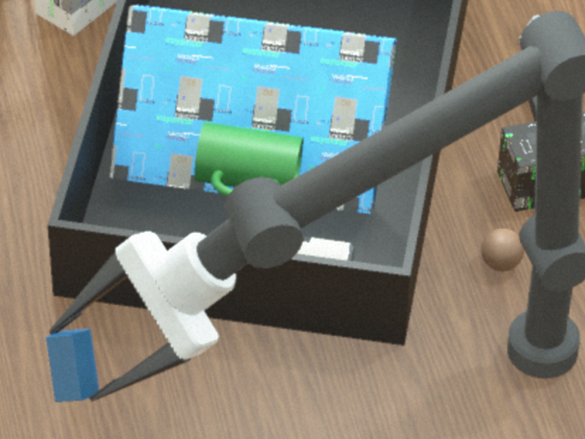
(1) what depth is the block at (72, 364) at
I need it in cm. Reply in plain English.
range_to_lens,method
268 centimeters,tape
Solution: It's 268 centimeters away.
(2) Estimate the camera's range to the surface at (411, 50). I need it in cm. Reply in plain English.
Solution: Depth: 327 centimeters.
